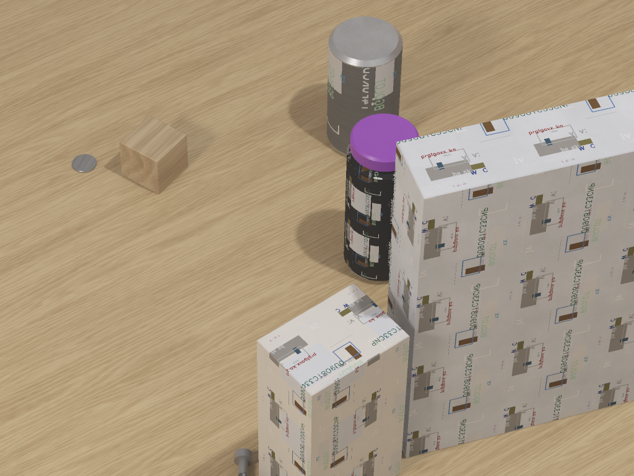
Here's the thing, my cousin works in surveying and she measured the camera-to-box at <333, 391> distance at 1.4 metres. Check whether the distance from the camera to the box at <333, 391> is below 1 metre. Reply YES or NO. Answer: NO
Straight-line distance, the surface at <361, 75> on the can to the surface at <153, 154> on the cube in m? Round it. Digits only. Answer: 0.2
